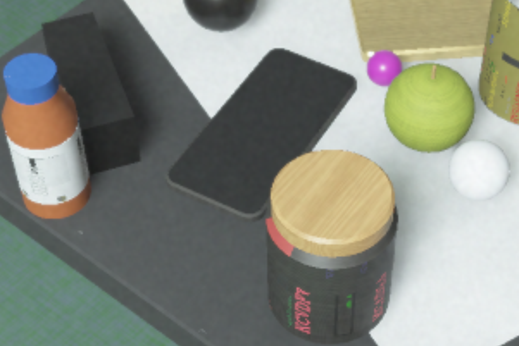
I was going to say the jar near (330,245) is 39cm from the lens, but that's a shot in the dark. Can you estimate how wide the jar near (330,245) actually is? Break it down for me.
Depth ≈ 65.0 cm
Endpoints: (268, 247), (393, 247)
Size in pixels = 393 - 268 = 125 px
Focal length ≈ 1180 px
Physical size = depth × size in pixels / focal length = 65.0 × 125 / 1180 = 6.9 cm
